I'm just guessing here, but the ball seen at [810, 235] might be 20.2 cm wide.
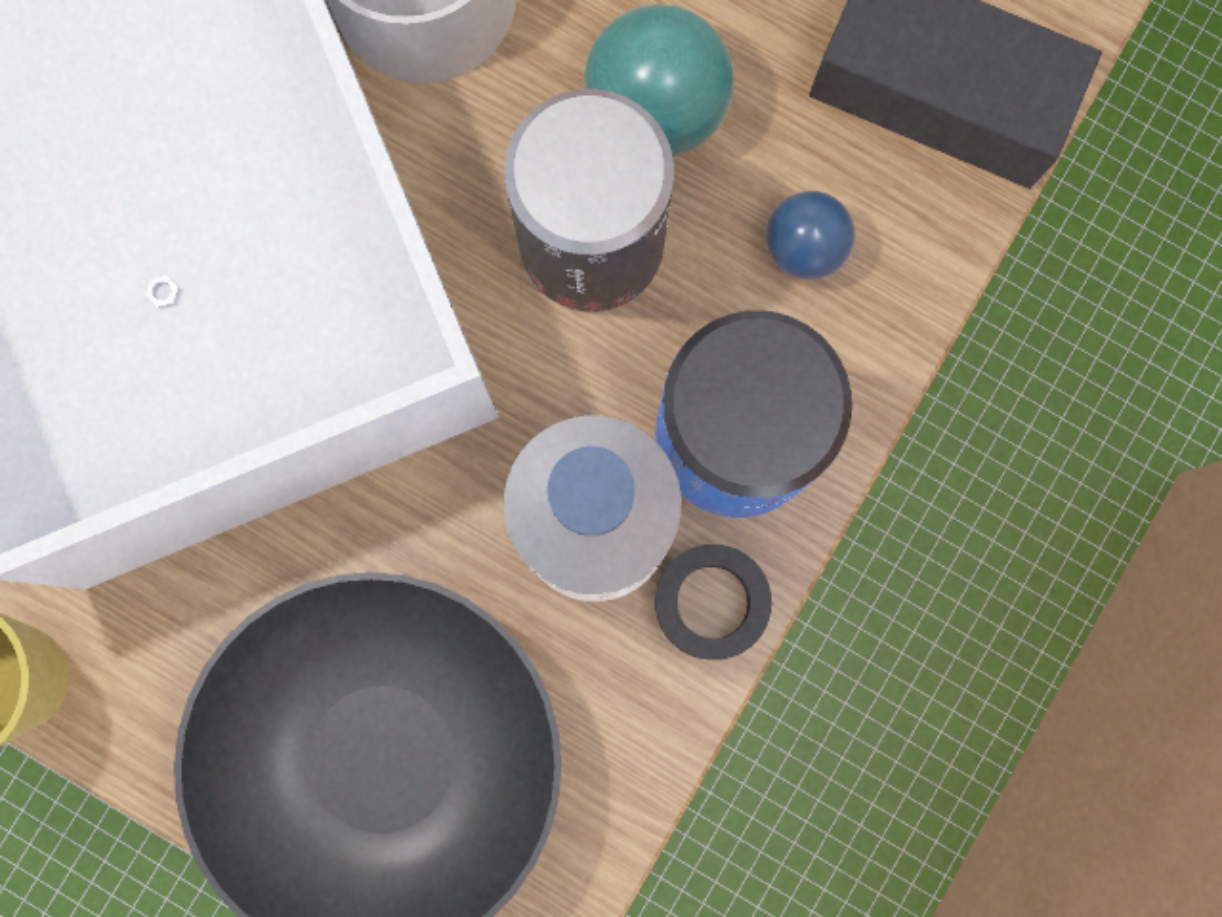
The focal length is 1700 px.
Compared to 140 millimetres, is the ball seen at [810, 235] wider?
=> No
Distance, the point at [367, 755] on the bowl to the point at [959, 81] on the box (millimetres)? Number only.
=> 391
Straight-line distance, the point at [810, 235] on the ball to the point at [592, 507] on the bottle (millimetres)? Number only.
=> 217
